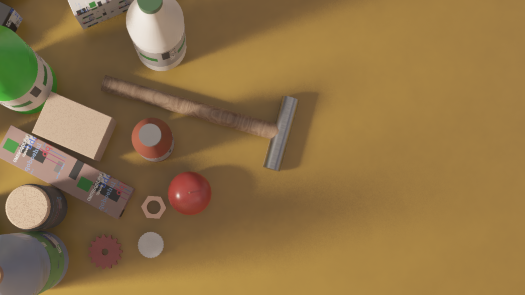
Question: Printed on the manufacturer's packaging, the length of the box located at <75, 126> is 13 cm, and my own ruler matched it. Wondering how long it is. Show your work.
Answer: Actual span: about 13.0 cm (as stated)
Answer: 13.0 cm
